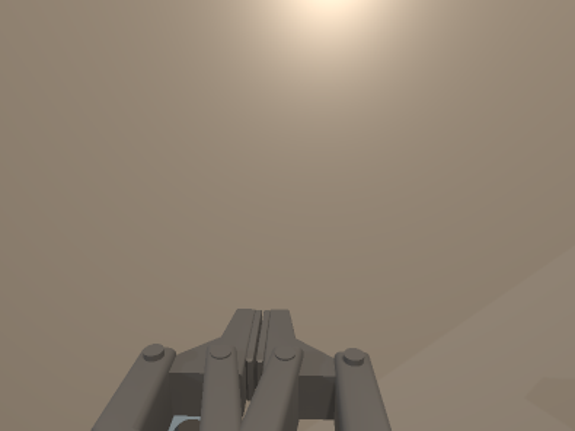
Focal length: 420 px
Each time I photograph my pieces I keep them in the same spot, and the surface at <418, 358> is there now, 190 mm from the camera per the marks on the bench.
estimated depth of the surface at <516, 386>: 190 mm
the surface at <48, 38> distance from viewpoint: 204 mm
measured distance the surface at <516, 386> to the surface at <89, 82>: 241 mm
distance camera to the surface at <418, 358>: 190 mm
